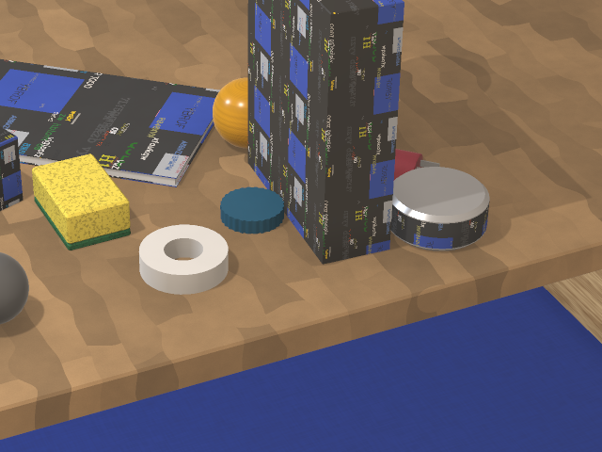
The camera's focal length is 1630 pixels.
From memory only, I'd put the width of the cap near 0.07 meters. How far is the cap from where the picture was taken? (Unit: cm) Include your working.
Actual size ≈ 5.3 cm
Edges: (220, 210), (283, 210)
Size in the image = 283 - 220 = 63 px
Depth = focal length × actual size / size in the image = 1630 × 5.3 / 63 = 137.1 cm
